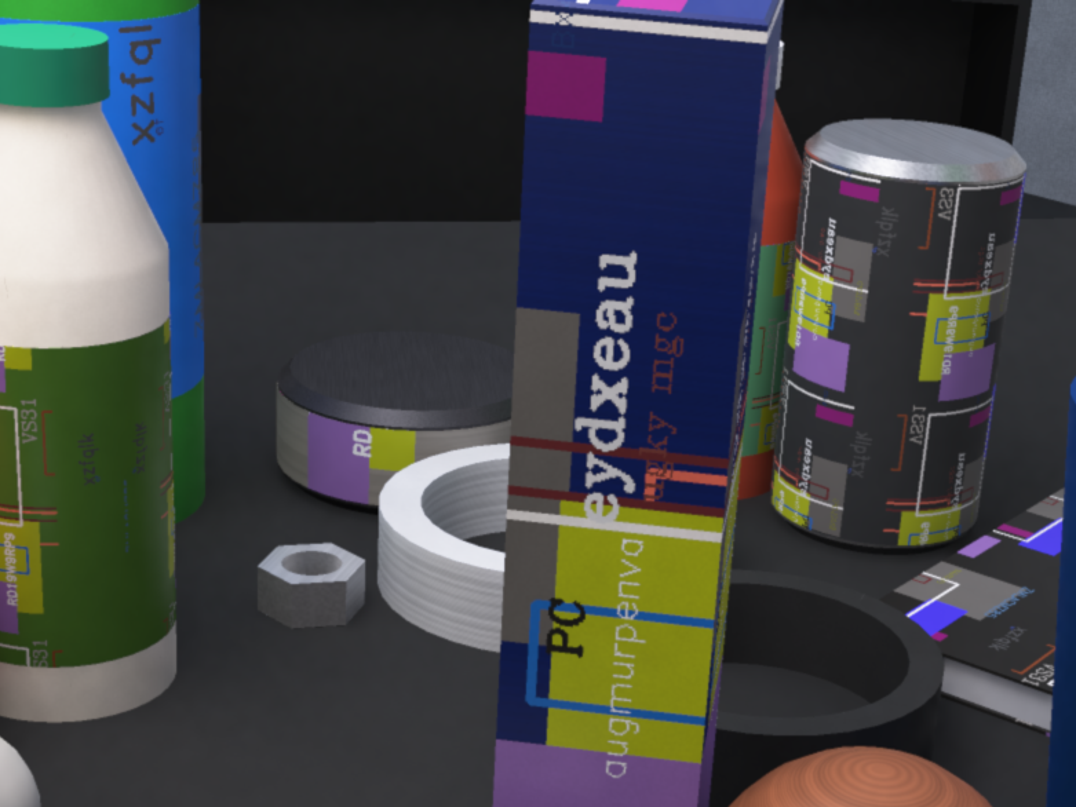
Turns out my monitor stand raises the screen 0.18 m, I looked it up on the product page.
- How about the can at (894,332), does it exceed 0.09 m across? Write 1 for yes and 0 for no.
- 0
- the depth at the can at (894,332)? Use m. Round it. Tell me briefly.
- Roughly 0.62 m from the viewpoint.
